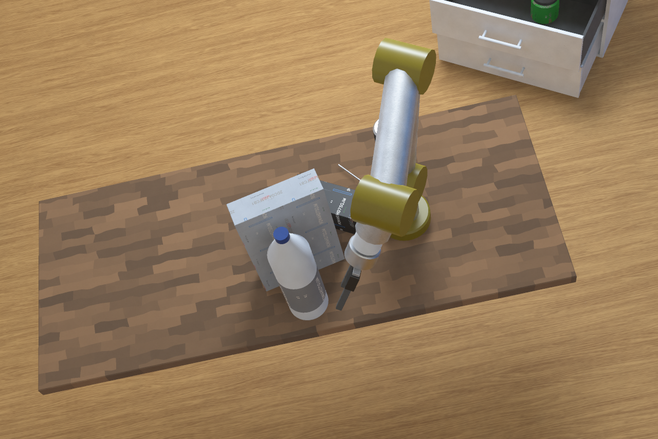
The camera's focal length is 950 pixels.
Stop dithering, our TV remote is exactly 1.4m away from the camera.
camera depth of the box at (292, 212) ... 1.9m
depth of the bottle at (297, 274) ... 1.9m
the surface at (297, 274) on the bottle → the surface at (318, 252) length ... 0.2m
